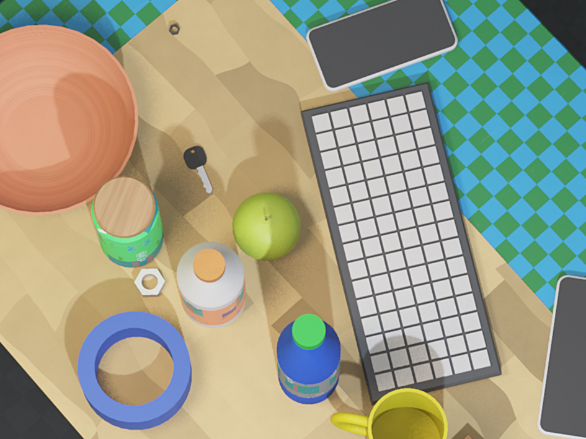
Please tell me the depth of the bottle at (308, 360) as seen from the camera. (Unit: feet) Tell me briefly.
Roughly 9.8 feet from the viewpoint.
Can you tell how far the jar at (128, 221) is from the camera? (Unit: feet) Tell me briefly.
Roughly 10 feet.
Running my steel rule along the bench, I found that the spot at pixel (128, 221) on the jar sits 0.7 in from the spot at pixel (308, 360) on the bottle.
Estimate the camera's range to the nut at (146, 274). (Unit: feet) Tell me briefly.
Somewhere near 10.4 feet.
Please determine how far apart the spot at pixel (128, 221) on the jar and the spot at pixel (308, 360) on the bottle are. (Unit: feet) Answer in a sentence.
I think there's been a mix-up: it looks like 0.7 feet, not 0.7 in.
